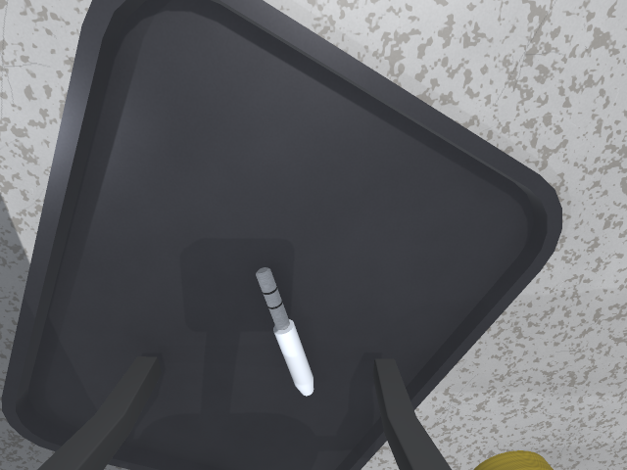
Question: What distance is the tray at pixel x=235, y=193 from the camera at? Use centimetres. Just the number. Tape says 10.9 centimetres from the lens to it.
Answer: 10.9

